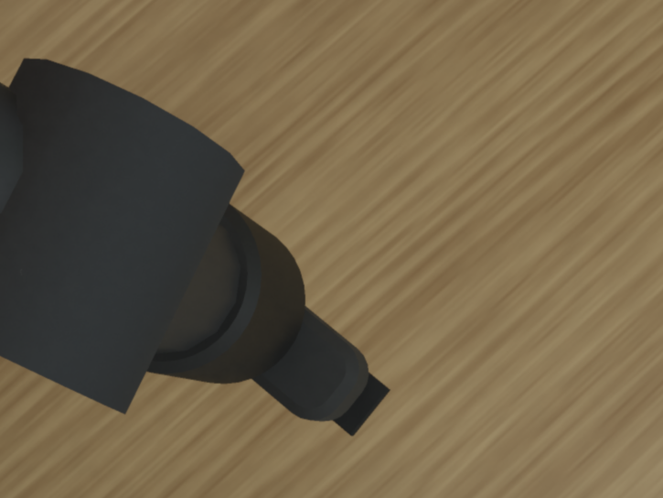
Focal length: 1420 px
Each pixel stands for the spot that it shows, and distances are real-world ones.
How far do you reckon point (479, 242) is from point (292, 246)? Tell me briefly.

Around 89 millimetres.

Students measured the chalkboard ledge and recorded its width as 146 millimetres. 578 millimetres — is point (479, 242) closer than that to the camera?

No.

